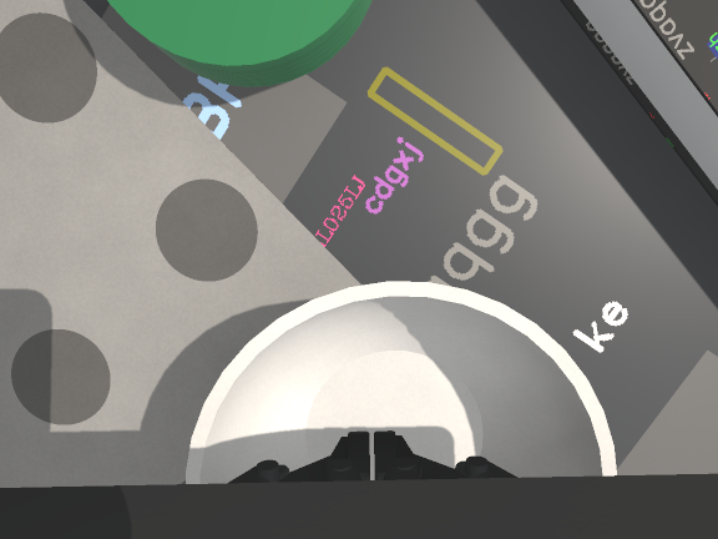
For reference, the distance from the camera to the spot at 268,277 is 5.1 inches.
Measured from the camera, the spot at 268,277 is 5.1 inches away.
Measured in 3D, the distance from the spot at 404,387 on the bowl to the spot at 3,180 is 4.3 inches.
